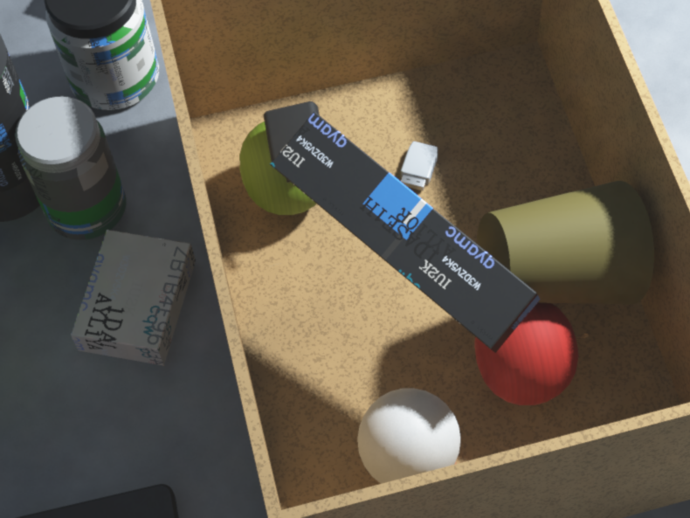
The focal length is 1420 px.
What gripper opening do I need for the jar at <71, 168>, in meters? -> 0.059
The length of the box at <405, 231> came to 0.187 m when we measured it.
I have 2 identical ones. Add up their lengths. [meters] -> 0.374
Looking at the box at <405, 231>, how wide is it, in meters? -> 0.044
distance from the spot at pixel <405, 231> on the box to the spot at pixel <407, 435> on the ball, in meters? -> 0.128
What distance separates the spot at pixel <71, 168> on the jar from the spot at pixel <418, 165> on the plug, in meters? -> 0.259
